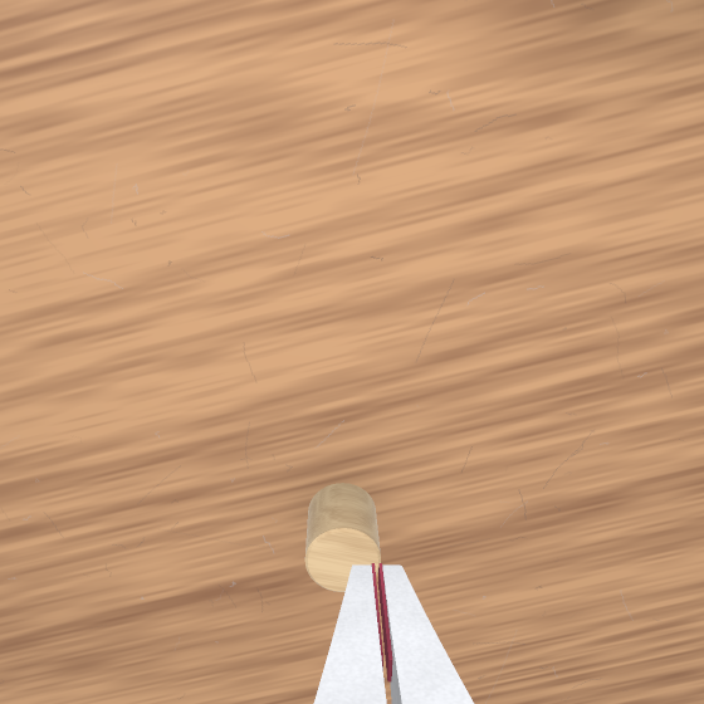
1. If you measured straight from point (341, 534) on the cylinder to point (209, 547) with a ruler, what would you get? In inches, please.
2.3
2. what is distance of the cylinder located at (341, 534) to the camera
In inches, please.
7.6
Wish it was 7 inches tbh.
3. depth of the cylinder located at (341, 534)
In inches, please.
7.6
